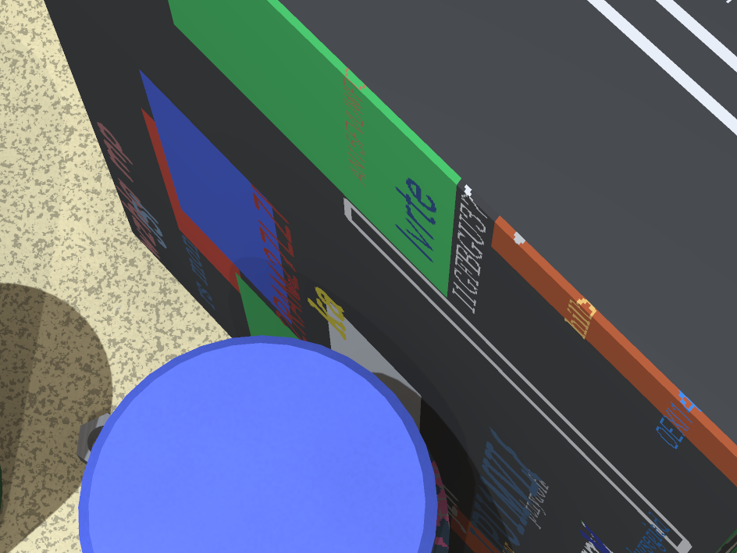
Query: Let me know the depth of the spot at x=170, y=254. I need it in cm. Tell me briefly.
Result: Maybe 42 cm.
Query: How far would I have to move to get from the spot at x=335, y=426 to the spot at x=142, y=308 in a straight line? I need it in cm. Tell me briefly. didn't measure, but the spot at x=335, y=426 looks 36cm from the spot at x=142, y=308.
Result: About 17.6 cm, straight-line.
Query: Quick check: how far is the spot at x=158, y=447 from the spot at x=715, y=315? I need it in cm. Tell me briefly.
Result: ~10.5 cm
